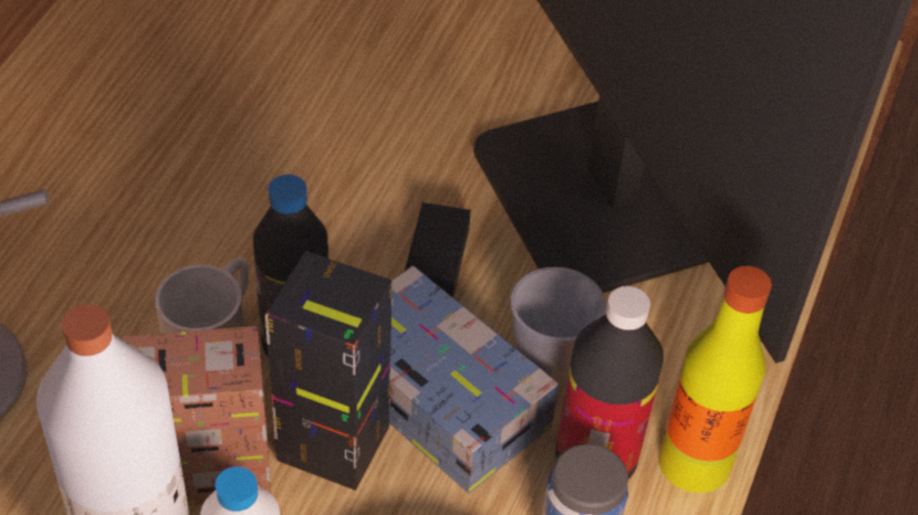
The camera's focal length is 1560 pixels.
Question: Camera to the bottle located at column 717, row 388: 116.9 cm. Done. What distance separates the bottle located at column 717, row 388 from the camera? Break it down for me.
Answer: Depth ≈ 116.9 cm, as given
So the depth is 116.9 cm.
